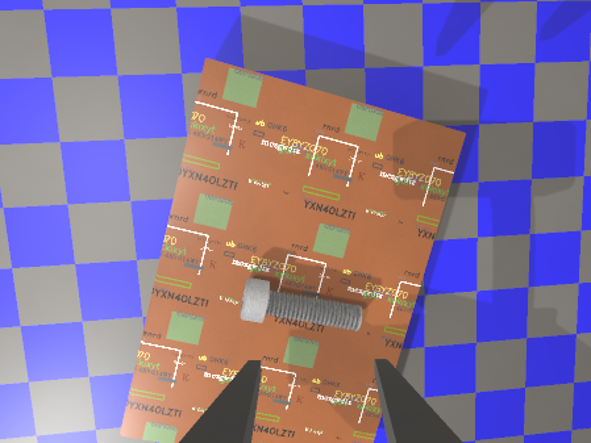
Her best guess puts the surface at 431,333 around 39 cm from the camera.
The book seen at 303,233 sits 21.1 cm from the camera.
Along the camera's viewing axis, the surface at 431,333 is 24.6 cm out.
